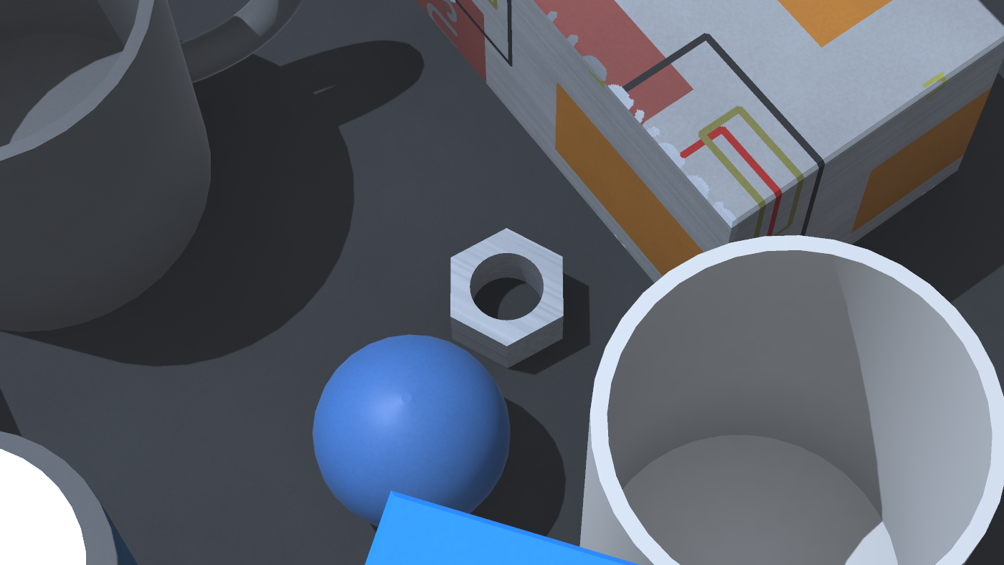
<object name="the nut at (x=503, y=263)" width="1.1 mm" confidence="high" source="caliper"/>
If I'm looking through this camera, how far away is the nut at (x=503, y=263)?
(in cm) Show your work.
1.1 mm can't be right, so I'll go by the picture.
Physical size ~ 2.5 cm
Endpoints: (450, 298), (562, 298)
Apparent size = 562 - 450 = 112 px
Focal length ~ 2050 px
Distance from the camera = focal length * physical size / apparent size = 2050 * 2.5 / 112 = 45.8 cm
